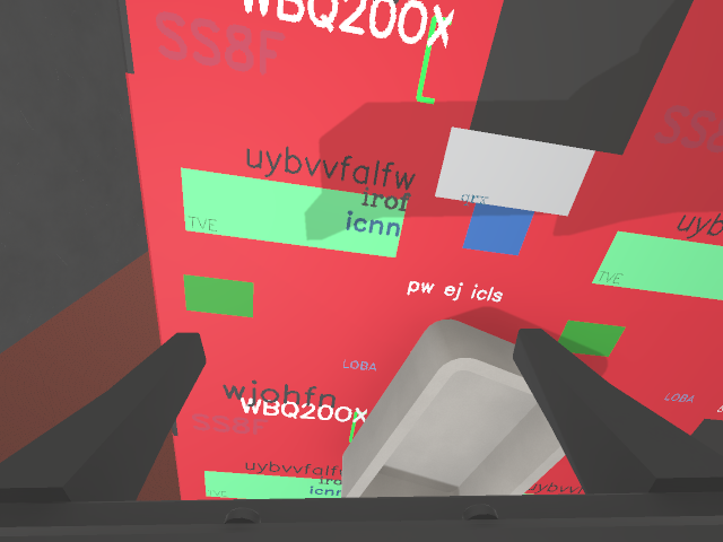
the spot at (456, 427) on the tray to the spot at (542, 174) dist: 14.5 centimeters
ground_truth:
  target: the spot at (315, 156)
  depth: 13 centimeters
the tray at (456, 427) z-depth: 19.3 centimeters
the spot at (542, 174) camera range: 13.5 centimeters
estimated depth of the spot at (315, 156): 13 centimeters
